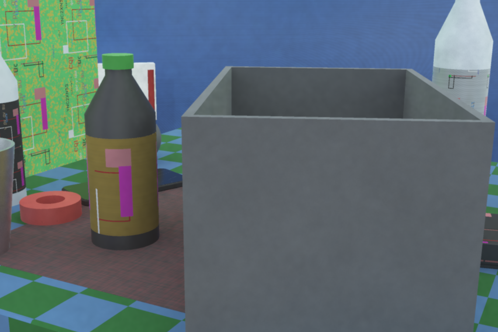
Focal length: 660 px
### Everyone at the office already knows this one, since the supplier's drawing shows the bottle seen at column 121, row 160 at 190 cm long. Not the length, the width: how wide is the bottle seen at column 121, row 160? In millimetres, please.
about 68 mm

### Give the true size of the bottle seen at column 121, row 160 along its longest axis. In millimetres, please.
I think there's been a mix-up: it looks like 192 mm, not 190 cm.

